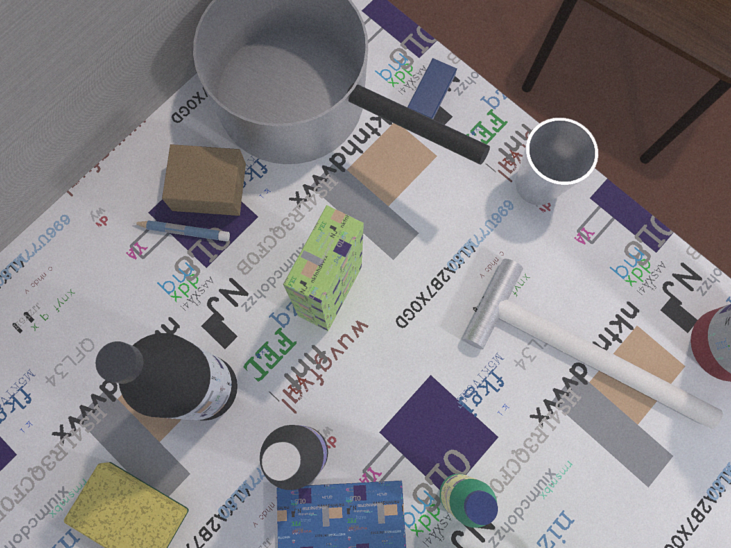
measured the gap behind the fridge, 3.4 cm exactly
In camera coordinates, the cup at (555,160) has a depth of 82.6 cm.
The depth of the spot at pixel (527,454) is 76.8 cm.
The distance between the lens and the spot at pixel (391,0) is 194.1 cm.
